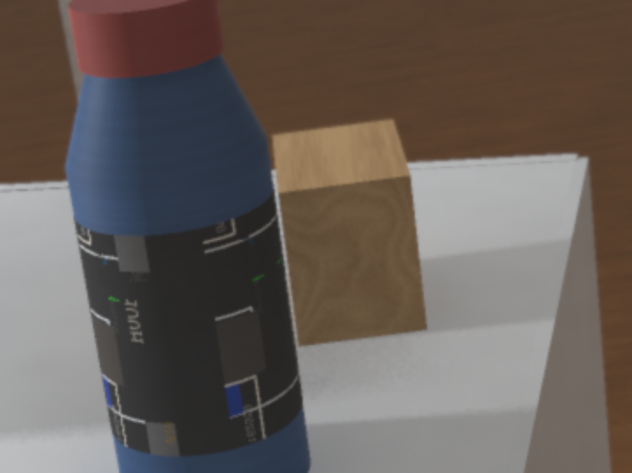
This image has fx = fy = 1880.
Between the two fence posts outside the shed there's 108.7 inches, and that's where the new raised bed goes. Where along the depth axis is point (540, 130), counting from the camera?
It's roughly 98.7 inches from the lens.
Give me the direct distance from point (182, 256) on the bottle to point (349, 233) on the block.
About 3.8 inches.
